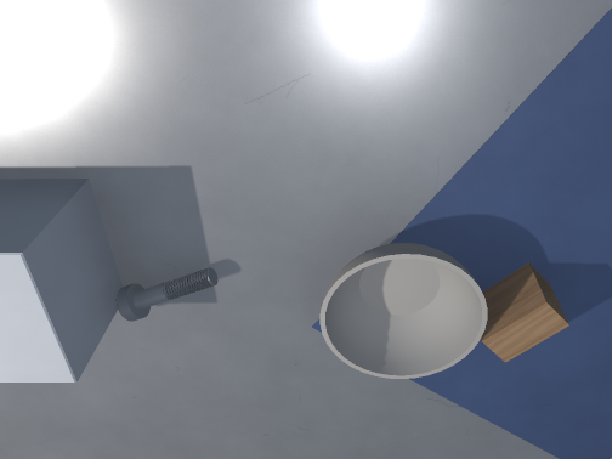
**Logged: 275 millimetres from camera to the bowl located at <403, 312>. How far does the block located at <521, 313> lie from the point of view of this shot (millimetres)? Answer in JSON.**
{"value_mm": 238}

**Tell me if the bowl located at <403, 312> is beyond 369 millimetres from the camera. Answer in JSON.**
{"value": false}

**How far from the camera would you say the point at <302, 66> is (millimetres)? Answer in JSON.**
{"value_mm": 214}

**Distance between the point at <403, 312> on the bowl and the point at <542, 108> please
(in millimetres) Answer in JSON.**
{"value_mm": 120}

